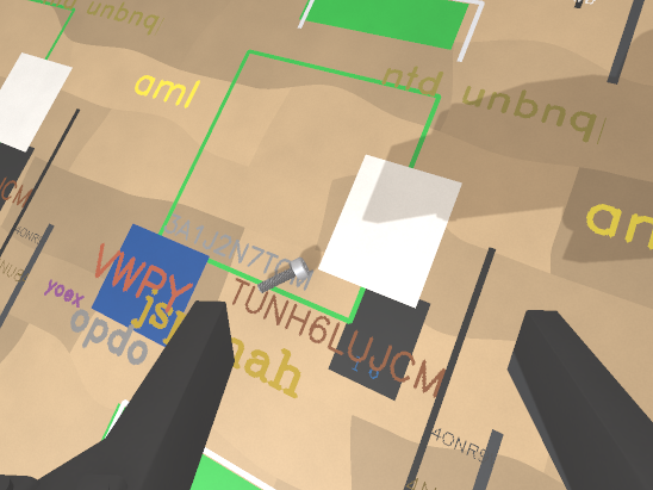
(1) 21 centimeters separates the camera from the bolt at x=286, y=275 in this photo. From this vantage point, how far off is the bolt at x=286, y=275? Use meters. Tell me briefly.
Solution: The depth is 0.21 m.
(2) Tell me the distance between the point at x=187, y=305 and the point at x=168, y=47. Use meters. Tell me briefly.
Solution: I get 0.192 m.
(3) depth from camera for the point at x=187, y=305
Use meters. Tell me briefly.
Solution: That's 0.228 m.
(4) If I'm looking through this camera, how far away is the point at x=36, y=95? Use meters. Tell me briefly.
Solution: Depth: 0.296 m.
